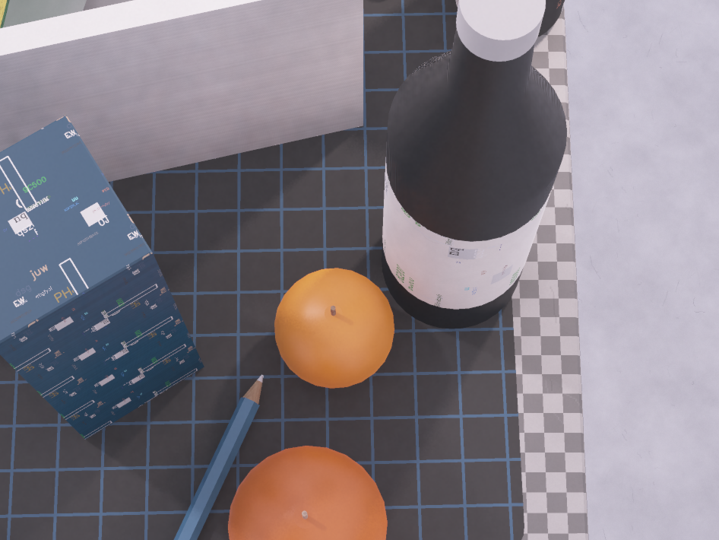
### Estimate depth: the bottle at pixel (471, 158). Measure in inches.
22.6 in

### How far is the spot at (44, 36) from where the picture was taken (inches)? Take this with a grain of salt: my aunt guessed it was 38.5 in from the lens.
25.2 in

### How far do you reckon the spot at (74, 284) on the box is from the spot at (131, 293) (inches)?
1.4 in

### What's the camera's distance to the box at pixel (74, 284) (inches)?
22.7 in

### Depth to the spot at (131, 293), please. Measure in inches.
23.9 in

